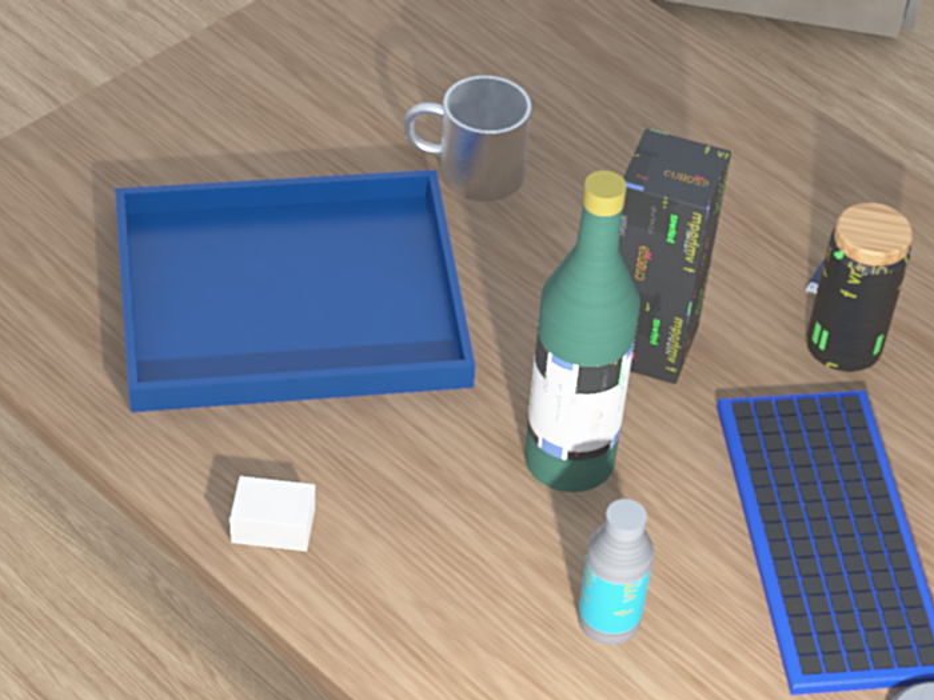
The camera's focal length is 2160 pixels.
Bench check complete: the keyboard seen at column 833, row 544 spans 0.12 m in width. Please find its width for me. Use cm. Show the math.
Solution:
Actual size ≈ 12.0 cm (from the question)
No estimate is needed, so the answer is 12.0 cm.
